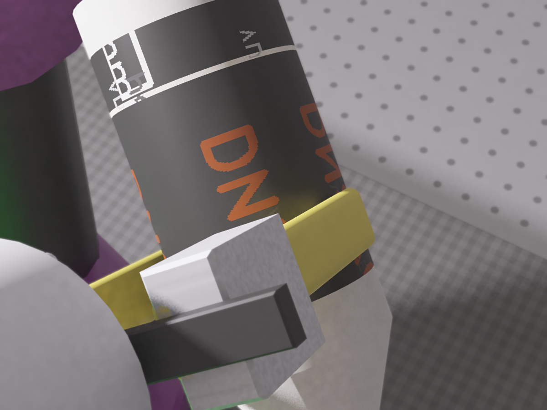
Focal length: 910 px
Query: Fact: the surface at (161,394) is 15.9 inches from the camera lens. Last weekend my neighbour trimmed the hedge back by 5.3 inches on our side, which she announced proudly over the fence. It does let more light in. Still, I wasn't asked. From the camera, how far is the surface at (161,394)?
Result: 15.9 inches
